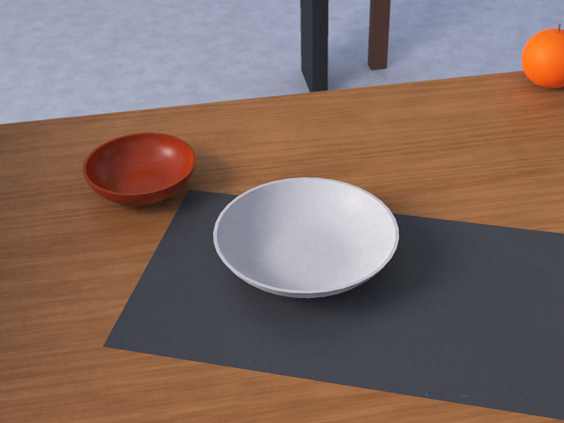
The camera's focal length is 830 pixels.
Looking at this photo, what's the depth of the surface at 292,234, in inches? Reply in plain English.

The surface at 292,234 is at a depth of 30.5 inches.

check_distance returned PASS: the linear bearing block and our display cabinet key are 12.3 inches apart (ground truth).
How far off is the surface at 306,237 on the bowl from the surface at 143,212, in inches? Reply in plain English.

The 3D distance between the surface at 306,237 on the bowl and the surface at 143,212 comes to 6.5 inches.

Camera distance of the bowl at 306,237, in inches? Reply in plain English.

The bowl at 306,237 has a depth from the camera of 30.4 inches.

